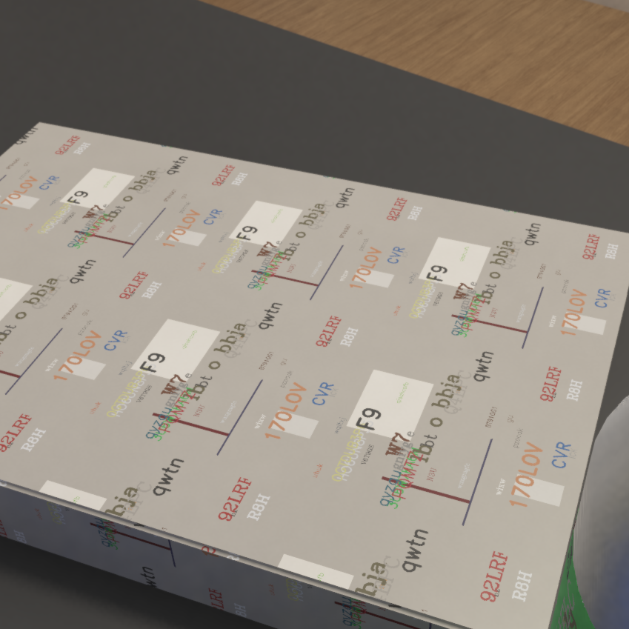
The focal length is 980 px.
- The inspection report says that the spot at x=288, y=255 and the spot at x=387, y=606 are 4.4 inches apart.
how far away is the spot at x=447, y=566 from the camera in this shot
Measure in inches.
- The camera is 7.6 inches from the spot at x=447, y=566.
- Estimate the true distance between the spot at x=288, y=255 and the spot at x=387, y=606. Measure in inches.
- You said it's 4.4 inches.
